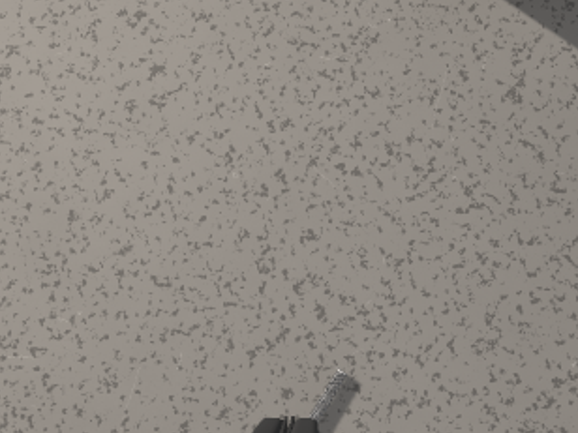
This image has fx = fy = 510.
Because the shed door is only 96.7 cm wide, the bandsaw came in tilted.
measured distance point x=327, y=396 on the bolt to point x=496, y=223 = 9.9 cm
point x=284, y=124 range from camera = 22.3 cm
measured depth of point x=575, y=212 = 20.3 cm
